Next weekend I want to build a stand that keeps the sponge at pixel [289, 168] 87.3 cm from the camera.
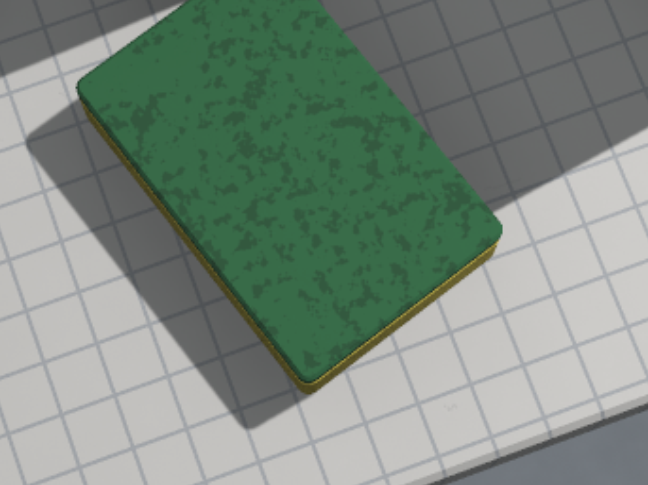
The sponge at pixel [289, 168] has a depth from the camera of 49.7 cm.
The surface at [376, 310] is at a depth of 48.8 cm.
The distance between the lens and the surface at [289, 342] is 48.6 cm.
